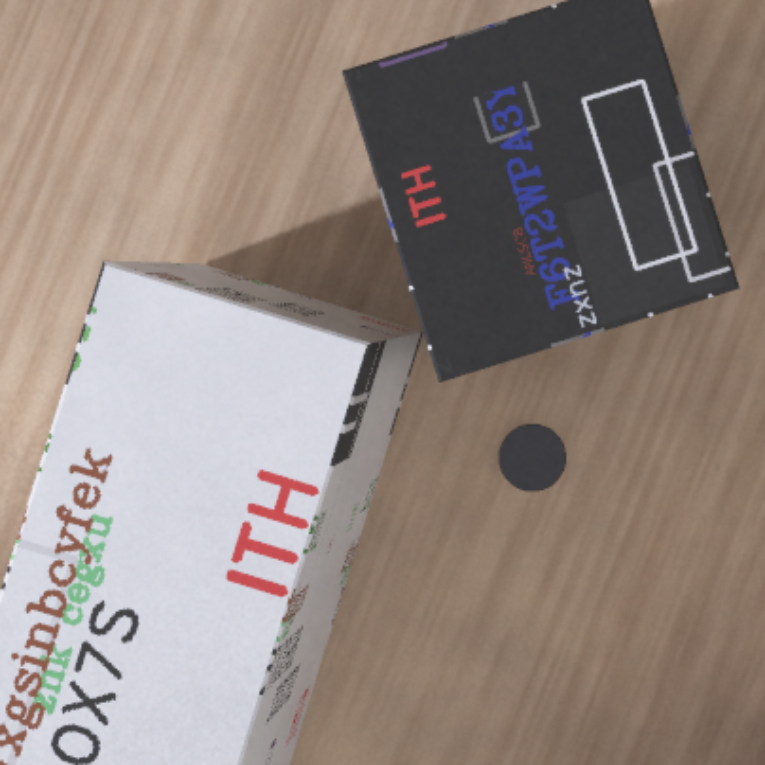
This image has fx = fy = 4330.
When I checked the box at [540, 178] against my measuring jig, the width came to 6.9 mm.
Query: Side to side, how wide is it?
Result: About 6.9 centimeters, going by the photo. Is 6.9 mm a typo?
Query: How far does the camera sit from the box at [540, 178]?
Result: about 95.4 centimeters
